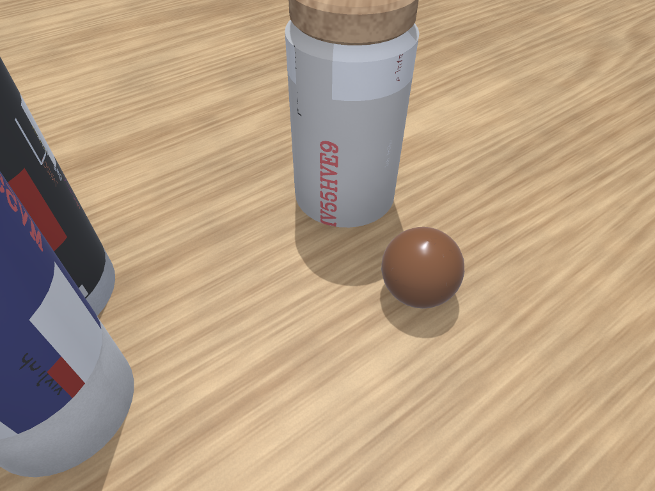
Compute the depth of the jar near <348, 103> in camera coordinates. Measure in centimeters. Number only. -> 20.4
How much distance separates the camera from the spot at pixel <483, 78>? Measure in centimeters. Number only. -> 38.6
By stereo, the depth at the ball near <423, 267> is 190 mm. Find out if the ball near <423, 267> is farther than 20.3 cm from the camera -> No
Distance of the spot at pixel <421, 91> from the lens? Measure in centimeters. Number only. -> 34.1
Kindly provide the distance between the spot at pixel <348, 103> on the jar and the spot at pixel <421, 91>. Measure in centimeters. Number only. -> 17.4
